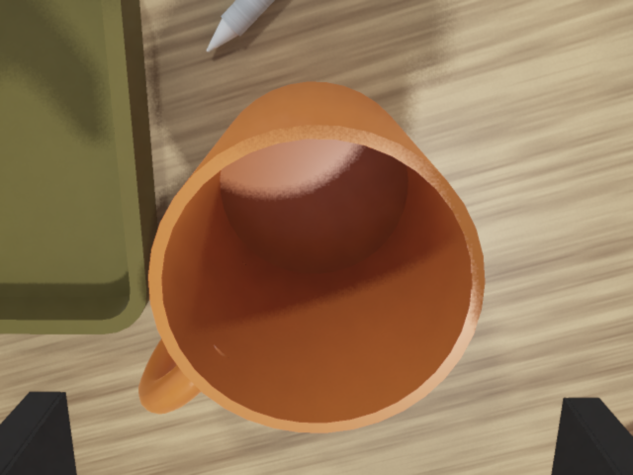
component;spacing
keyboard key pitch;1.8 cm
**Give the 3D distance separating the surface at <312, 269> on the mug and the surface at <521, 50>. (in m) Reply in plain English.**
From the surface at <312, 269> on the mug to the surface at <521, 50> it is 0.114 m.

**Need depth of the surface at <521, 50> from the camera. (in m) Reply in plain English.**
The range from the camera to the surface at <521, 50> is 0.219 m.

